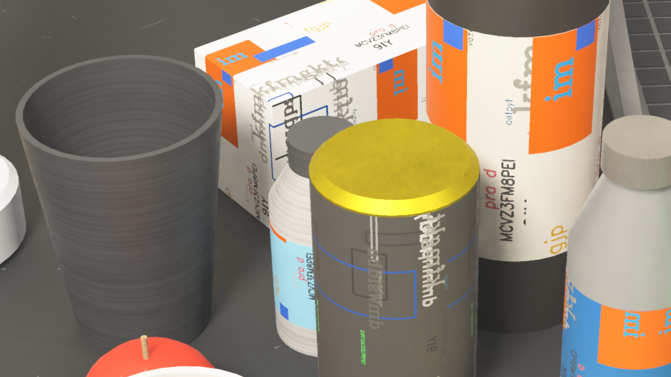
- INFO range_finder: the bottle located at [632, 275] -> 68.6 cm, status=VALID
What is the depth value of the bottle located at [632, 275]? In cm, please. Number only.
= 68.6
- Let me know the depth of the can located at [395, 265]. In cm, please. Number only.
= 71.4
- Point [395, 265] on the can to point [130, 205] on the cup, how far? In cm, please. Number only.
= 13.3
